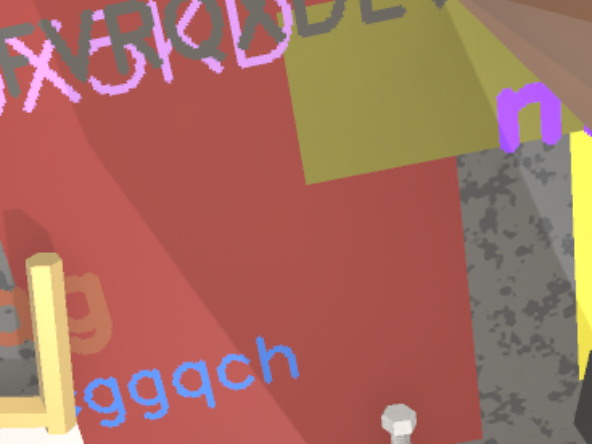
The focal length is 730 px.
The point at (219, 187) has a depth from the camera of 10.2 centimeters.
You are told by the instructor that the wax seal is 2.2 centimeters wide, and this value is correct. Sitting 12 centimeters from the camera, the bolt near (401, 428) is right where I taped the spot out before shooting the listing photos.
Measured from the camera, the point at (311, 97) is 10.2 centimeters away.
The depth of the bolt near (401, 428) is 12 centimeters.
